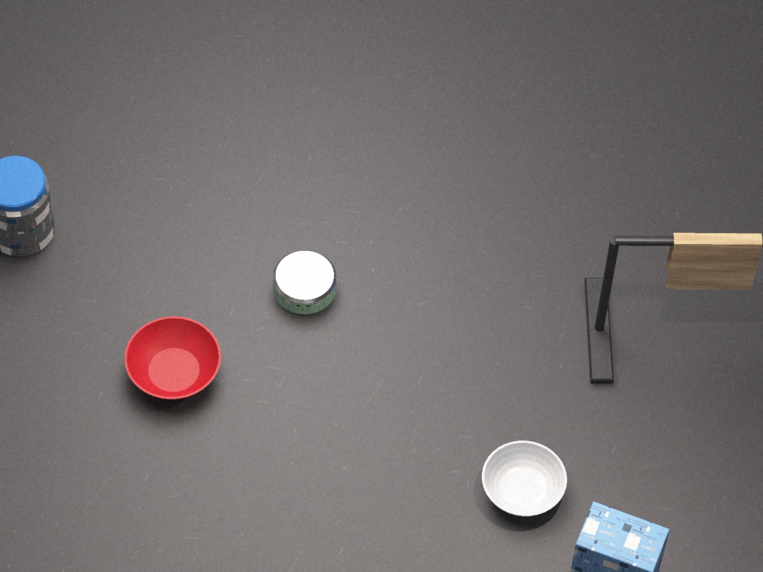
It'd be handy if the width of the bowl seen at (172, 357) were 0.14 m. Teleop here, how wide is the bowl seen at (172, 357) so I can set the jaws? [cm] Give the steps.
Distance ≈ 340.2 cm
Opposite edges: (124, 358), (220, 358)
Size in the image = 220 − 124 = 96 px
Focal length ≈ 2610 px
Actual size = distance × size in the image / focal length = 340.2 × 96 / 2610 = 12.5 cm
